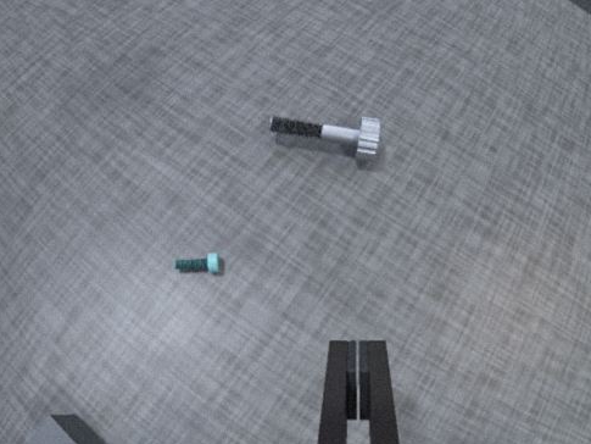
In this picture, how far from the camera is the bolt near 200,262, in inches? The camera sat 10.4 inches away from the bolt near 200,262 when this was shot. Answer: 10.4 inches.
